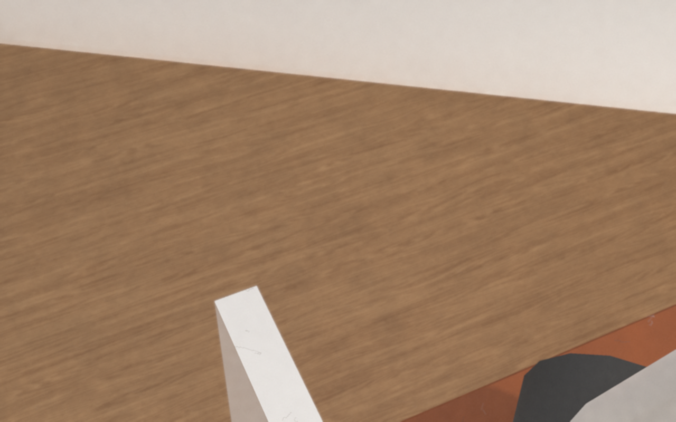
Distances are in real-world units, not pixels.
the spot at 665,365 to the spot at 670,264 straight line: 125.2 centimeters
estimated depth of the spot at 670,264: 154.9 centimeters
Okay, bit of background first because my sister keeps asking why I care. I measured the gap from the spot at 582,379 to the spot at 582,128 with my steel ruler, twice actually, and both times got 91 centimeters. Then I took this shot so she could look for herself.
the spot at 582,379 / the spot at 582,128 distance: 91 centimeters
